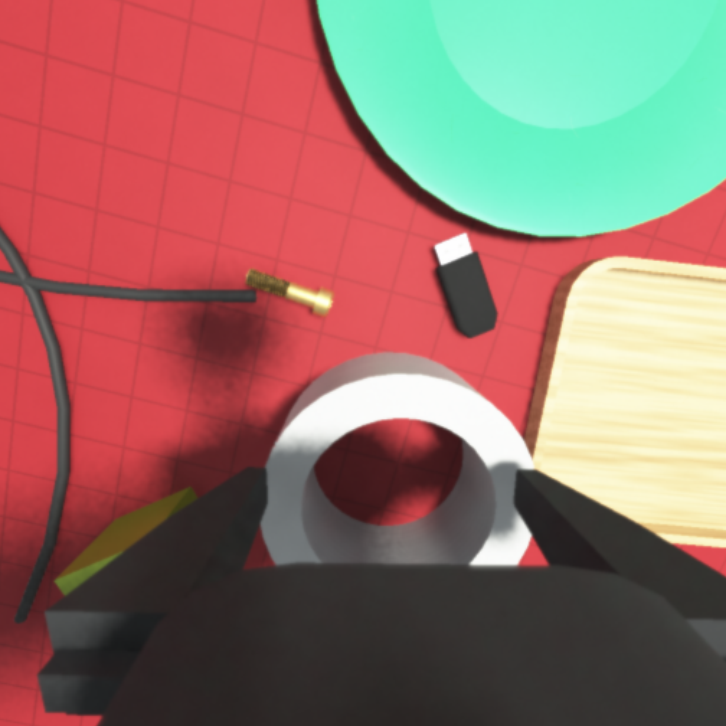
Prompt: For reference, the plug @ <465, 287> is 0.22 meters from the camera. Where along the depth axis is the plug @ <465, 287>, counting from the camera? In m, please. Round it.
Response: 0.22

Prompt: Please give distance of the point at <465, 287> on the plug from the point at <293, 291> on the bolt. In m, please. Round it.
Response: 0.09

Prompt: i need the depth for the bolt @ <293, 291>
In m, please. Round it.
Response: 0.22

